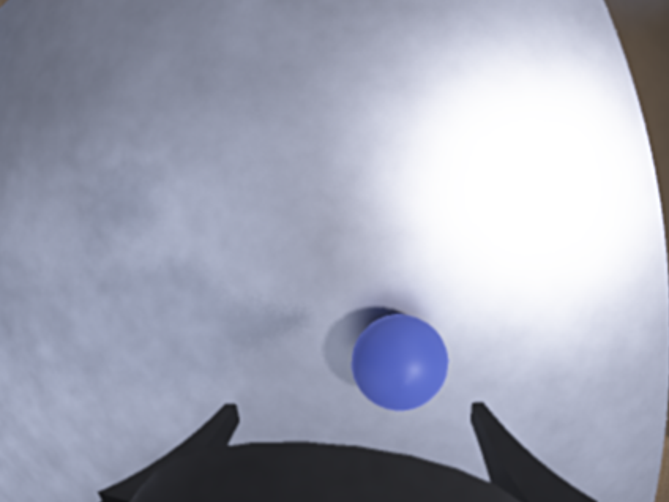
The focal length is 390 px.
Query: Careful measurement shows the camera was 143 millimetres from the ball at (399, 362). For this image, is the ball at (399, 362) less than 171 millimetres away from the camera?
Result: Yes
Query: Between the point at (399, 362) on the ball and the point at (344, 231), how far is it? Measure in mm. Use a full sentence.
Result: Going straight from the point at (399, 362) on the ball to the point at (344, 231) covers 65 millimetres.
